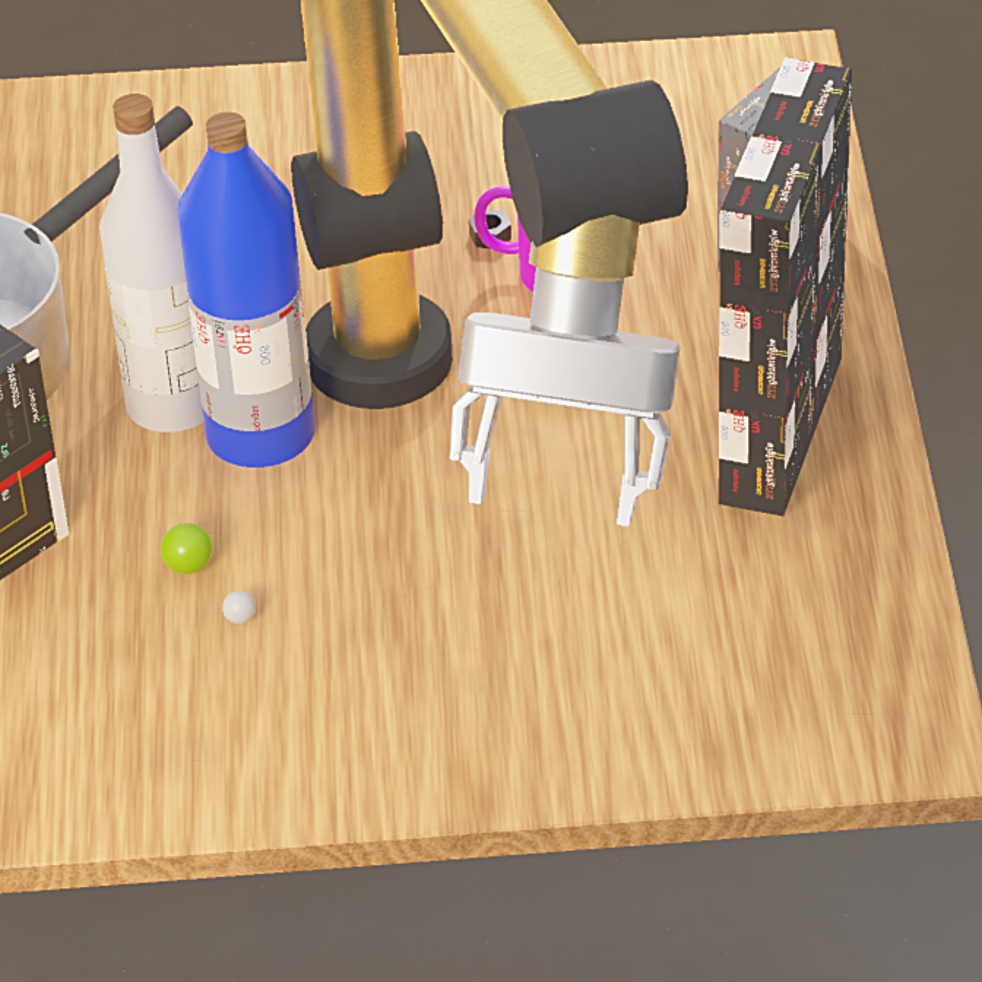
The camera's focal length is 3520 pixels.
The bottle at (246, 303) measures 0.09 m across.
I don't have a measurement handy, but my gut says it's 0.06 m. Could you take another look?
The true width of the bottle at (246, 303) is 0.09 m.
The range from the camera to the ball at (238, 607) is 2.66 m.
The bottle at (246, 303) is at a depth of 2.69 m.
